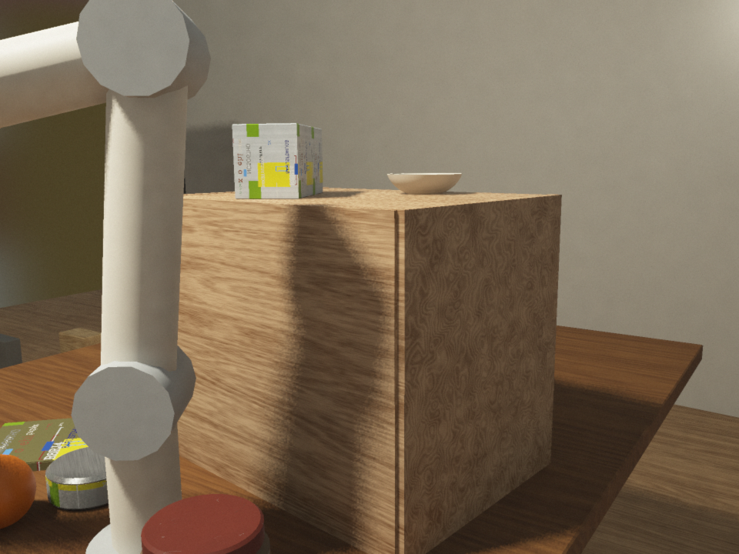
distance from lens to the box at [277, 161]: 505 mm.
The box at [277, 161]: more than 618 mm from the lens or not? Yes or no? no
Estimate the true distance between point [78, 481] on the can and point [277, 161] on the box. around 282 mm
